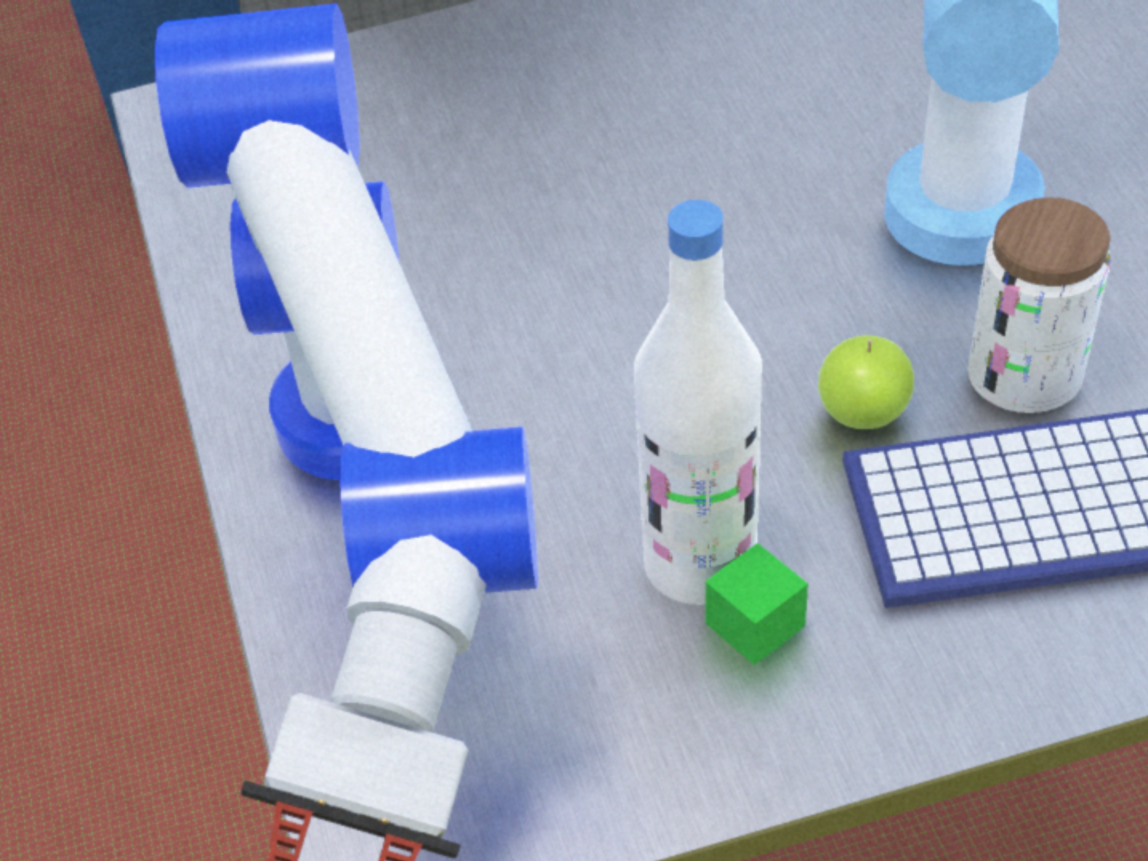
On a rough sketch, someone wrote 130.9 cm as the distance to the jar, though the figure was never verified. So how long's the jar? about 14.7 cm
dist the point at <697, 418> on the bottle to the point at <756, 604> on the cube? about 14.5 cm
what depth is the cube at about 114.2 cm
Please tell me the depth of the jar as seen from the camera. about 118.3 cm
